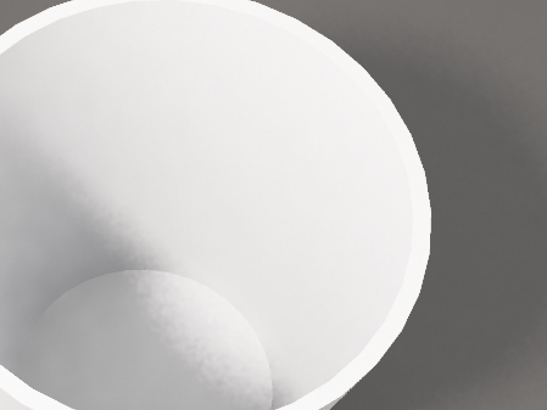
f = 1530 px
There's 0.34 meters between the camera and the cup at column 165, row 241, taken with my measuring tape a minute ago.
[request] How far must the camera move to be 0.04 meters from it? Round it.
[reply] 0.3 meters
